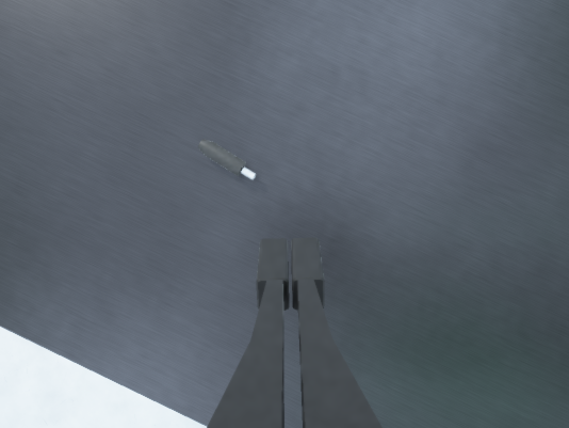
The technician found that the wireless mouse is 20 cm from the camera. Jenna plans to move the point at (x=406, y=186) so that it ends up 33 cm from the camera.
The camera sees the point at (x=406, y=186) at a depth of 33.8 cm.
